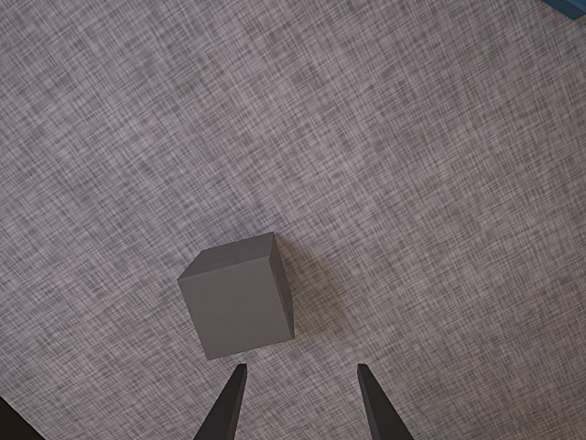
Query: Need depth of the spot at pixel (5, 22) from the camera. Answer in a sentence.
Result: I'd estimate 164 millimetres.
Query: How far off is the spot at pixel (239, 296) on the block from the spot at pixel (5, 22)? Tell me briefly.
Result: Straight line: 206 millimetres.
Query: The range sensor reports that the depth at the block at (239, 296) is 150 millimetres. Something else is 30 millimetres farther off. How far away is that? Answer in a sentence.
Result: That would be 180 millimetres.
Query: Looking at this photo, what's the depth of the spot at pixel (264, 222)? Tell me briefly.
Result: Depth: 193 millimetres.
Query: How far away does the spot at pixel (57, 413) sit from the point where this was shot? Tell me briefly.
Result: Depth: 222 millimetres.
